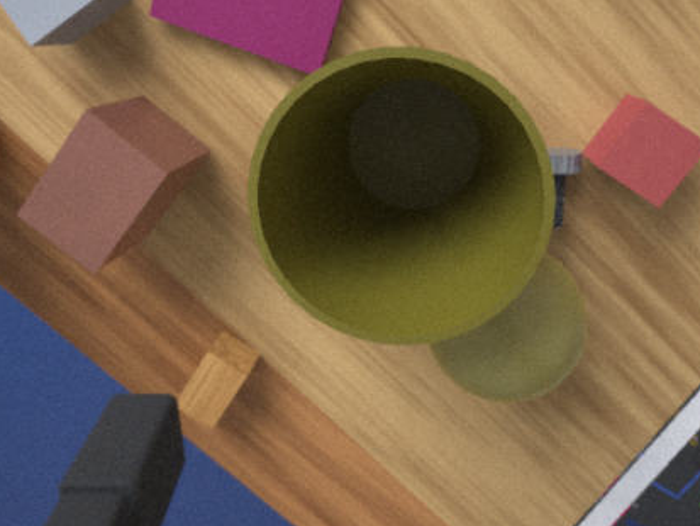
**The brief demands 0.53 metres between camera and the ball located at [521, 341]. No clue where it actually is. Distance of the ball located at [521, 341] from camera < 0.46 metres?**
Yep.

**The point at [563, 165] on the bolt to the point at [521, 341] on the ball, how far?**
Approx. 0.07 metres.

